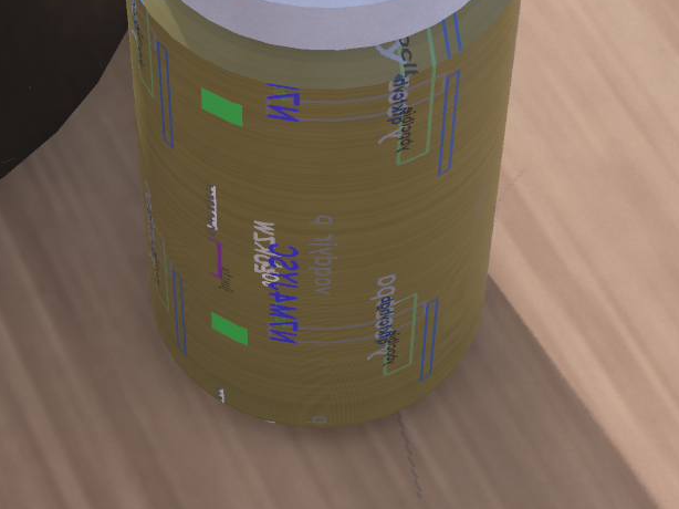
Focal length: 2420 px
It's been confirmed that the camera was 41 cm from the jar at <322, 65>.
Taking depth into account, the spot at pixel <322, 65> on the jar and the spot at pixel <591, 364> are 13.8 cm apart.
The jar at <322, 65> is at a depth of 41 cm.
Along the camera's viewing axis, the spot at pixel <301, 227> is 44.5 cm out.
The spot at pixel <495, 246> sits 53.9 cm from the camera.
